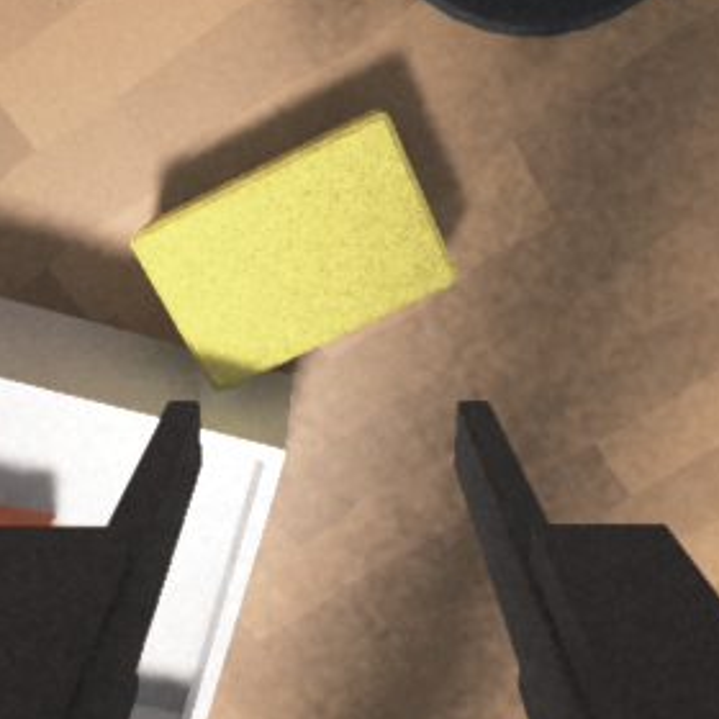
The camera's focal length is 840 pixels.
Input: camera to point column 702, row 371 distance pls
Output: Roughly 0.32 metres.
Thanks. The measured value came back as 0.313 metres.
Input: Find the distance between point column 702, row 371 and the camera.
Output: I'll go with the given 0.313 metres.
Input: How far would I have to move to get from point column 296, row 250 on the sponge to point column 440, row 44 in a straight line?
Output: Straight line: 0.083 metres.
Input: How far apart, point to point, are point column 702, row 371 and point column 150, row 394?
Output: 0.199 metres
